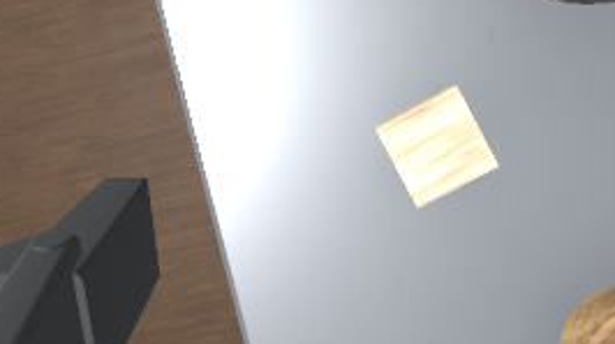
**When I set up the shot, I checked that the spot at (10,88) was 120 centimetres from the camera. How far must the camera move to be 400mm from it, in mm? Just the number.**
800

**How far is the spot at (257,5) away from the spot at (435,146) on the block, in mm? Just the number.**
59

